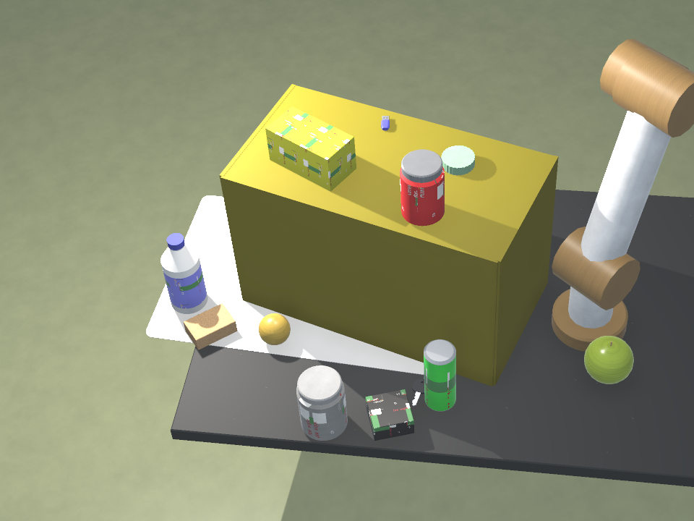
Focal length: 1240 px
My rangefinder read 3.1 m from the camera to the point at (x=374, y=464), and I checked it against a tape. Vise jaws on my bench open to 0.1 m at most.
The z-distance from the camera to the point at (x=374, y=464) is 3.1 m.
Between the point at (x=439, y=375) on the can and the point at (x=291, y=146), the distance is 0.5 m.
